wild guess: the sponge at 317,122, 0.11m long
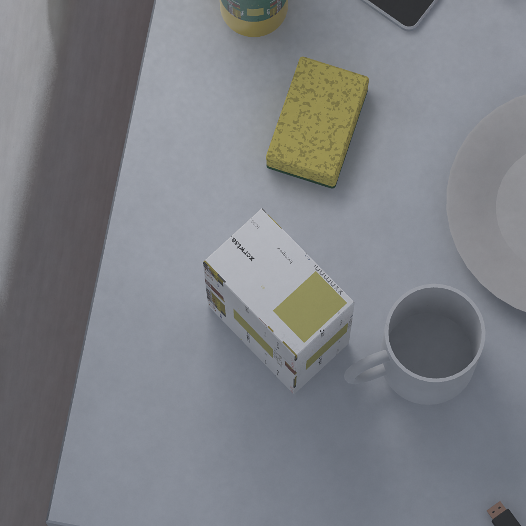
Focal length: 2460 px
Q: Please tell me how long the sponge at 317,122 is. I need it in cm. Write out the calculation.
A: Distance ~ 210.8 cm
Edges: (298, 178), (335, 66)
Size in the image = sqrt((335 - 298)**2 + (178 - 66)**2) = 118 px
Actual size = distance * size in the image / focal length = 210.8 * 118 / 2460 = 10.1 cm
